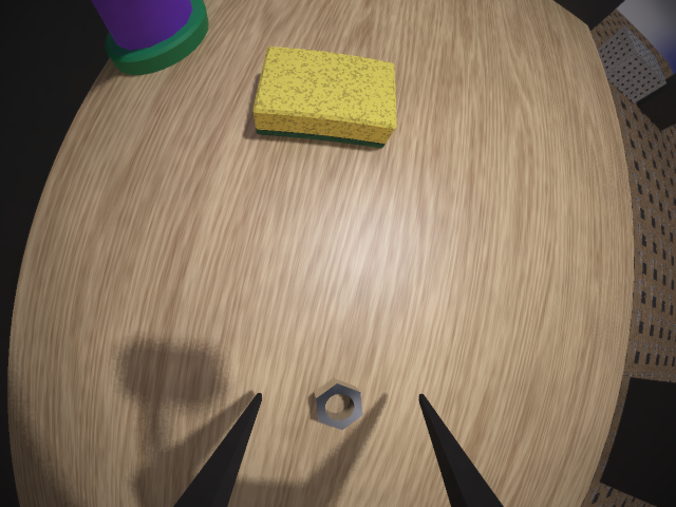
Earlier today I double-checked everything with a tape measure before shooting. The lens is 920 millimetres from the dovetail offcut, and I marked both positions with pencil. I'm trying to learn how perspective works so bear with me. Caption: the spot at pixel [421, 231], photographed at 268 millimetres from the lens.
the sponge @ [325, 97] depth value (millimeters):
231
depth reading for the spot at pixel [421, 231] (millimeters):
268
